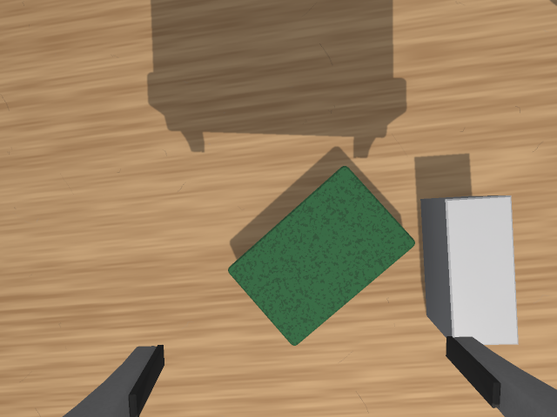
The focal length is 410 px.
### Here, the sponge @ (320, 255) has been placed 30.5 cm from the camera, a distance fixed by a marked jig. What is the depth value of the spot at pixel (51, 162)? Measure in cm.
36.9 cm.

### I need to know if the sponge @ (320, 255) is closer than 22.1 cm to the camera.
No.

